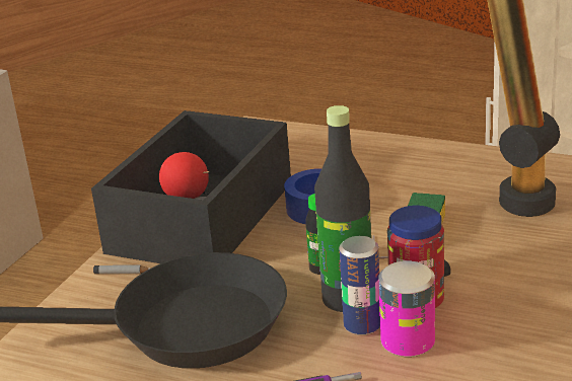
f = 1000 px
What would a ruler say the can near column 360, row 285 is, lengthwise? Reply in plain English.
The span of the can near column 360, row 285 along its longest direction is 0.14 m.
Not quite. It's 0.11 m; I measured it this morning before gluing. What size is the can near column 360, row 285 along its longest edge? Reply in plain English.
The span of the can near column 360, row 285 along its longest direction is 0.11 m.
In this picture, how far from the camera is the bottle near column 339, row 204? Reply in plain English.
The distance from the camera to the bottle near column 339, row 204 is 1.06 m.
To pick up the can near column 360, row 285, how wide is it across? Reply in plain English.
Edge to edge, the can near column 360, row 285 spans 0.04 m.
